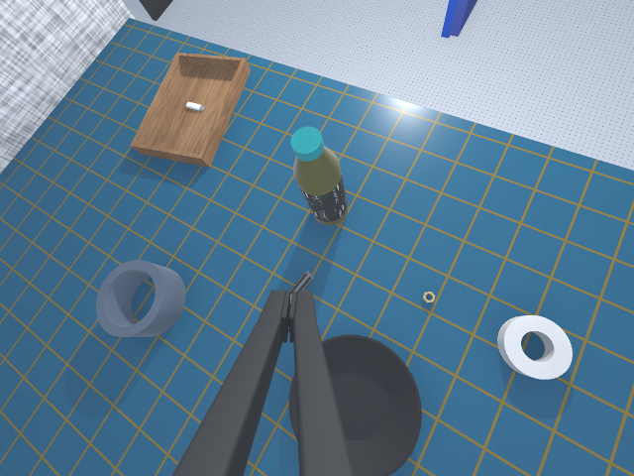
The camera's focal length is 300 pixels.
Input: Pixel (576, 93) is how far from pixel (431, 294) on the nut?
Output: 59.1 inches
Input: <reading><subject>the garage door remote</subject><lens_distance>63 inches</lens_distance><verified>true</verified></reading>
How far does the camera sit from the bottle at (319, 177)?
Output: 12.2 inches
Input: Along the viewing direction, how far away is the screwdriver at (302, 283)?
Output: 15.6 inches
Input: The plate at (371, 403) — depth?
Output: 13.8 inches
